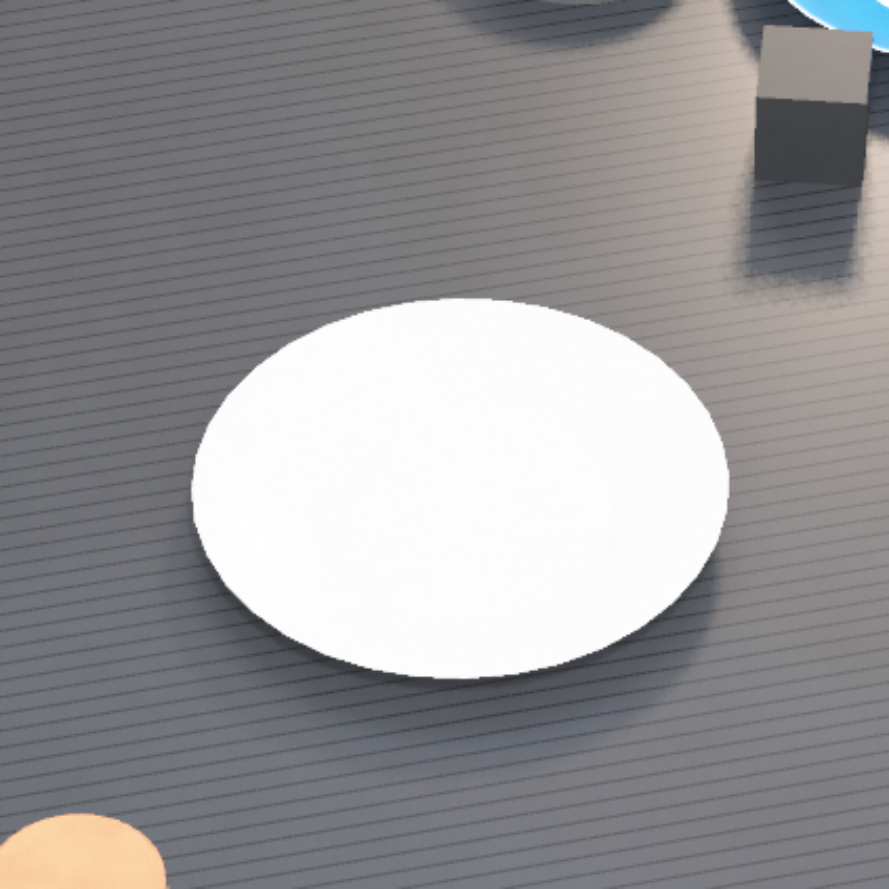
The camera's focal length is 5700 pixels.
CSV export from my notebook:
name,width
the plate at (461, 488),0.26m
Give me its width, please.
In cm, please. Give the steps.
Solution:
Physical span = 26.0 cm (given)
Answer: 26.0 cm
